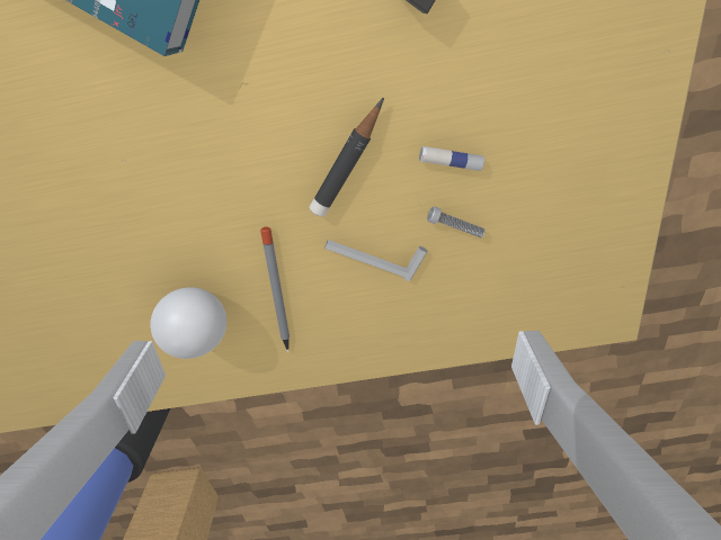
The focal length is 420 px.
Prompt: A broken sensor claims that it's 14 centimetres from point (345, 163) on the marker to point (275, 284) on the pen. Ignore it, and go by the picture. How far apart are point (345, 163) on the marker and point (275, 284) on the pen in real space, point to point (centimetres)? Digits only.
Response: 12

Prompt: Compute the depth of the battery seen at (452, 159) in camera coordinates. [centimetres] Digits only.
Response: 29

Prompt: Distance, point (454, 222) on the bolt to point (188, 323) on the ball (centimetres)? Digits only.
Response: 21

